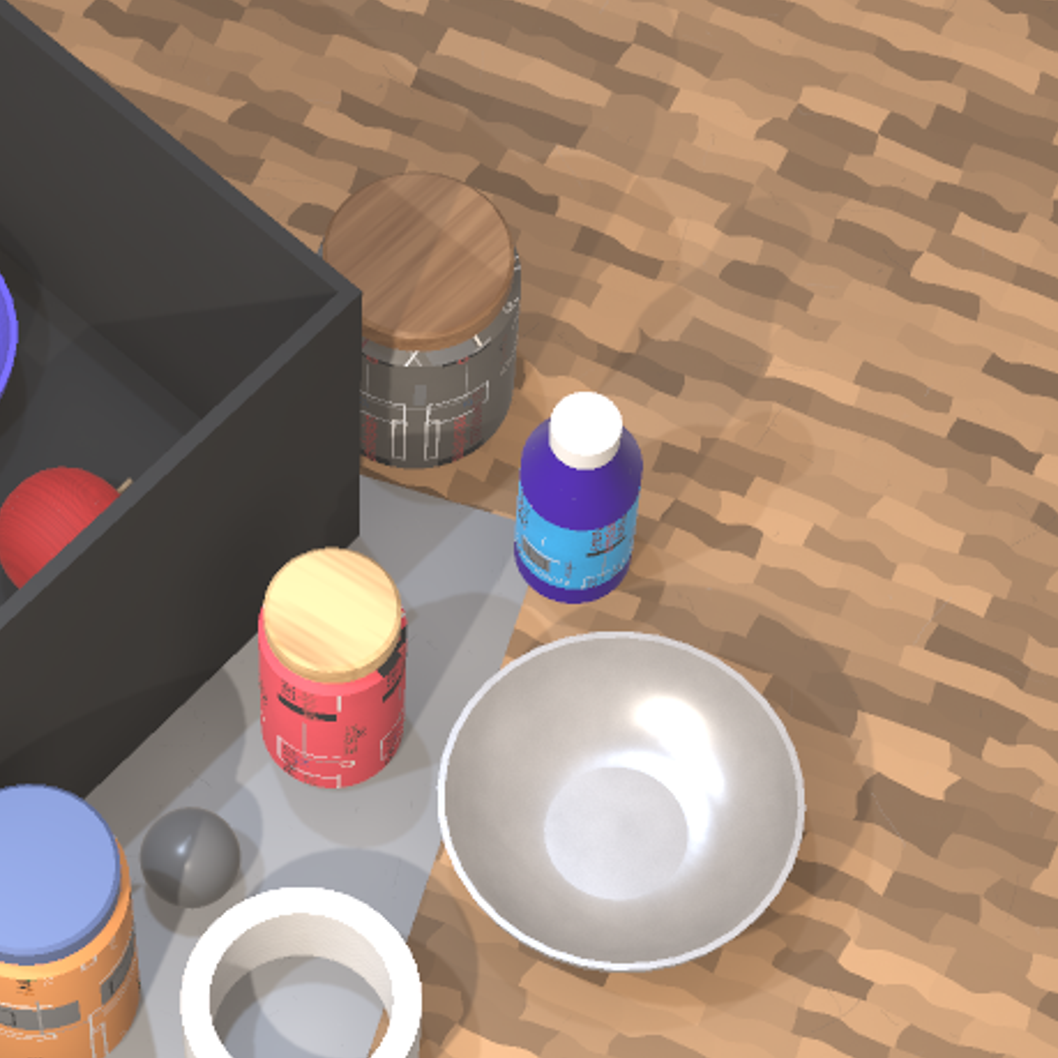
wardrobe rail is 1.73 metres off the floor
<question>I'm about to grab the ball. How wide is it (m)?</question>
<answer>0.04</answer>
